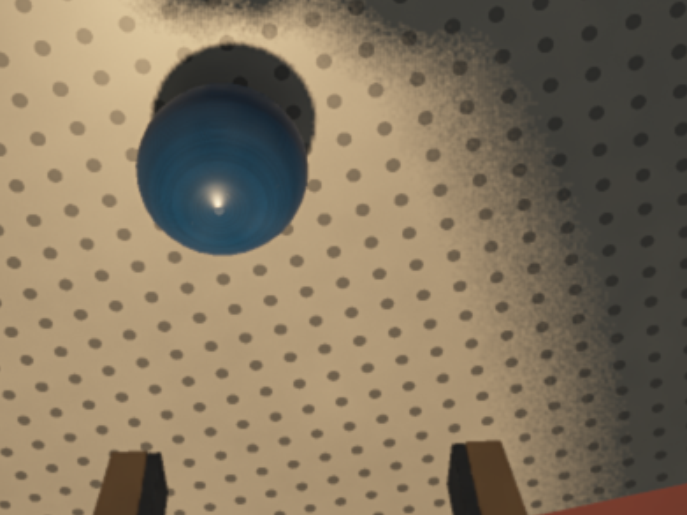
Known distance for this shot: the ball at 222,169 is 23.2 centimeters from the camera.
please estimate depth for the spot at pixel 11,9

25.3 centimeters

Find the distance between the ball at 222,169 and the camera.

23.2 centimeters

